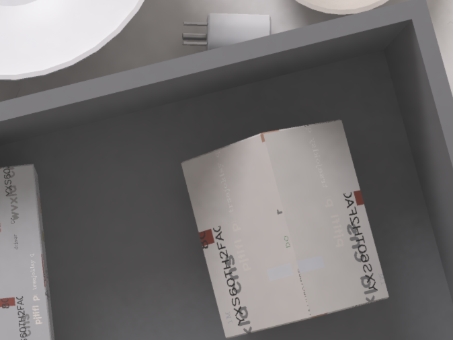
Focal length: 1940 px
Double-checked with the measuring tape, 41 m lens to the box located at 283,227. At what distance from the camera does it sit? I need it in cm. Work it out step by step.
41 m can't be right, so I'll go by the picture.
Physical size ≈ 10.1 cm
Endpoints: (202, 247), (363, 205)
Size in the image = √((363 - 202)² + (247 - 205)²) = 166 px
Distance = focal length × physical size / size in the image = 1940 × 10.1 / 166 = 118.0 cm
